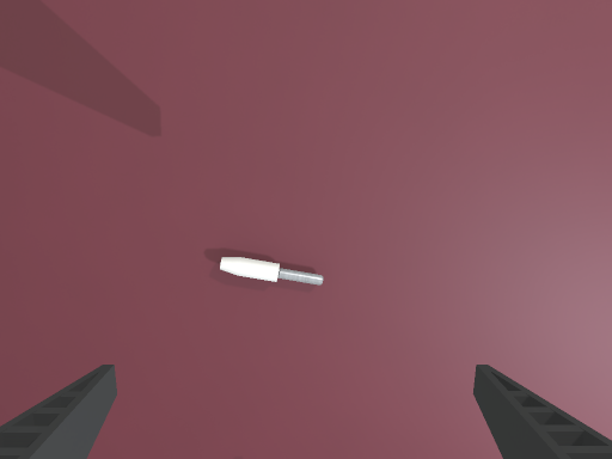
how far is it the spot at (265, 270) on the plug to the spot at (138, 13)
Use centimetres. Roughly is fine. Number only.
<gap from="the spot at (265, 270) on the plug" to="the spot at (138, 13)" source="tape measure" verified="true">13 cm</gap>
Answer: 13
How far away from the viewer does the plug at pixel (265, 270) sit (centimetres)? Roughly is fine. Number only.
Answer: 25
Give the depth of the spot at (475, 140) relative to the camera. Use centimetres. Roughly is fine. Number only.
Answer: 25
